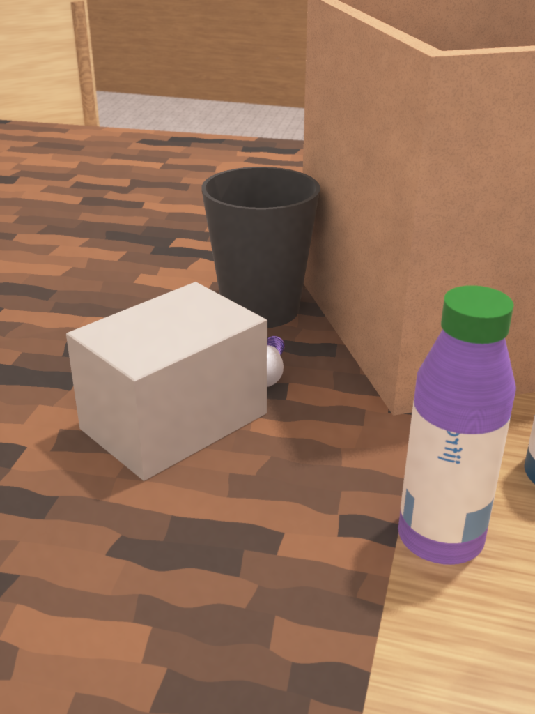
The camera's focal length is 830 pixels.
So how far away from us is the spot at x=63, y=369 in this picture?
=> 570 mm
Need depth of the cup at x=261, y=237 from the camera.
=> 569 mm
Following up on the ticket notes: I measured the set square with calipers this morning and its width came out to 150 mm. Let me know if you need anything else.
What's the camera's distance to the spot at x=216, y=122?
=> 3780 mm
